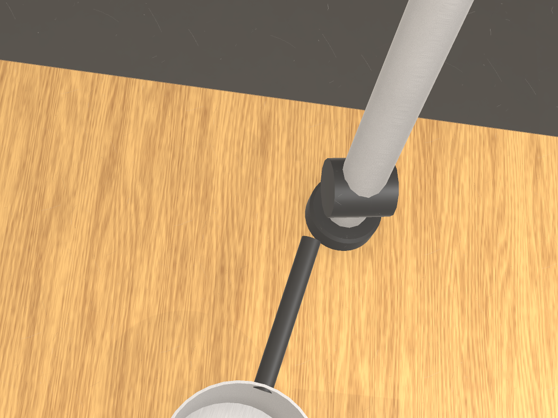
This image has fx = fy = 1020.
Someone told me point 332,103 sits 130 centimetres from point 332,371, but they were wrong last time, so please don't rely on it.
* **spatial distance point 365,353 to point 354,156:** 25.2 centimetres
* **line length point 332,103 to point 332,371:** 103.1 centimetres
